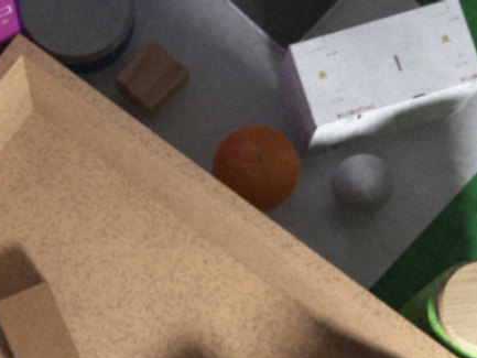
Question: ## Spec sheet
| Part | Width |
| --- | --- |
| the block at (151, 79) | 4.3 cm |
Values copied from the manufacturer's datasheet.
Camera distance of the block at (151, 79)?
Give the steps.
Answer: True size = 4.3 cm (as stated)
Opposite edges: (130, 101), (173, 57)
Size in pixels = √((173 - 130)² + (101 - 57)²) = 62 px
Focal length ≈ 1390 px
Distance from the camera = focal length × true size / size in pixels = 1390 × 4.3 / 62 = 96.4 cm
